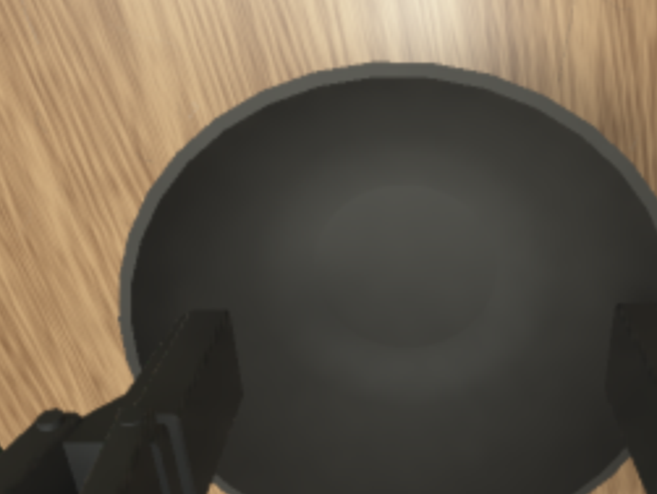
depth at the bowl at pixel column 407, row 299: 0.201 m
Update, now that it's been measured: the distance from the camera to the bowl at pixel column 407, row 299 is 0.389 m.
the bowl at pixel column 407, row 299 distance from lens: 0.389 m
